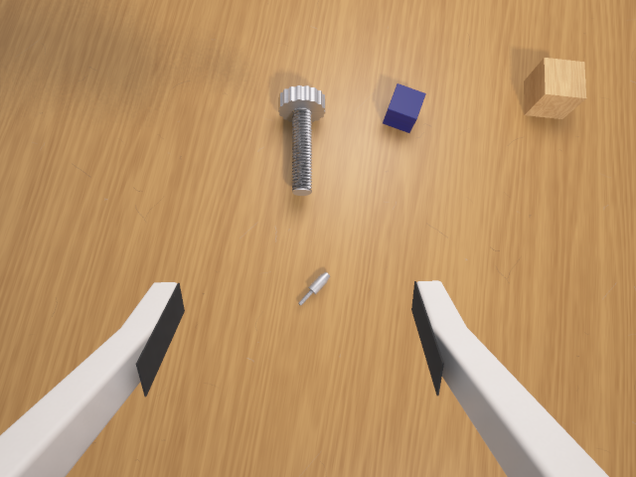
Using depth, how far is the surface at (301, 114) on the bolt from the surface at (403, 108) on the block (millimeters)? Just about 103 mm.
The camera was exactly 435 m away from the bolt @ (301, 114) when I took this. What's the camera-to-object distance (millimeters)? Roughly 435 mm. The 435 m figure must have the wrong number or unit.
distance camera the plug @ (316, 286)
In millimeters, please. Somewhere near 420 mm.
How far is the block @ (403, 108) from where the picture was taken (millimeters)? It's about 444 mm away.
